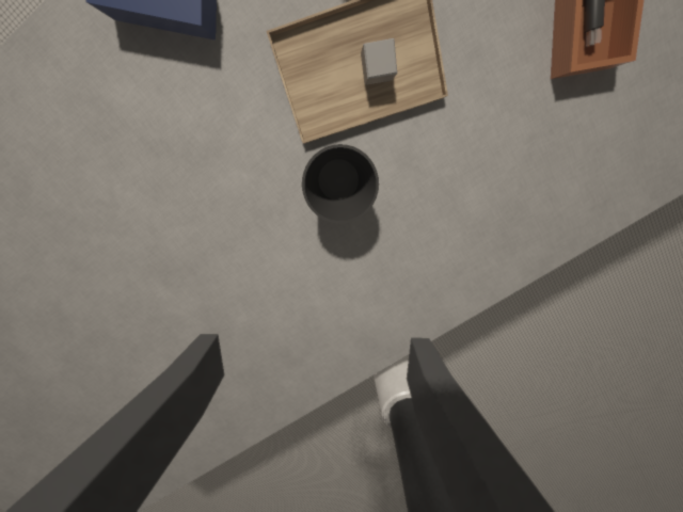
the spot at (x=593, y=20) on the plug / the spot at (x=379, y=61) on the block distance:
24.7 cm.
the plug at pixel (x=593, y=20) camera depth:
32.9 cm.
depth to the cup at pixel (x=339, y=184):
38.7 cm.
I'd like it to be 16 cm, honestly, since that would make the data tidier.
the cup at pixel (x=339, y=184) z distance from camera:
38.7 cm.
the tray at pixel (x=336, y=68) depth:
34.6 cm.
